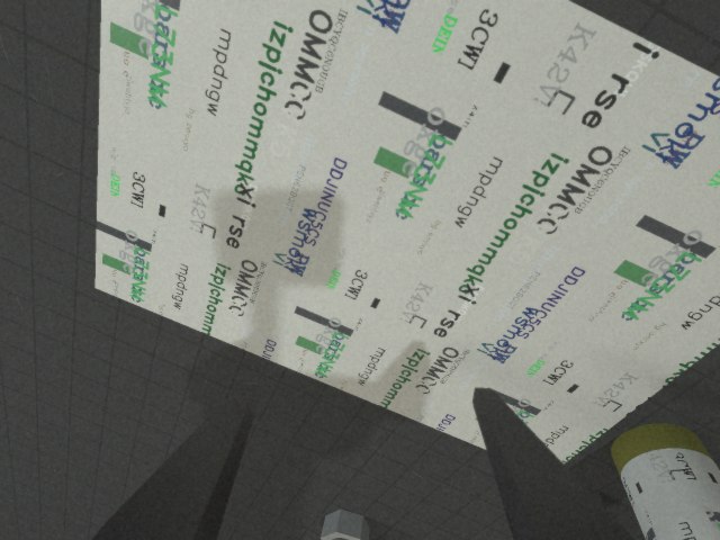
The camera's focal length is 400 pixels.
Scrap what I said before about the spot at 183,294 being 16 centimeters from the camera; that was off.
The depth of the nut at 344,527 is 30.1 centimeters.
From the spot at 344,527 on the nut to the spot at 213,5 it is 33.2 centimeters.
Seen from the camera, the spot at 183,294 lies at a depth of 22.1 centimeters.
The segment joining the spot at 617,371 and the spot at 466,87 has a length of 15.9 centimeters.
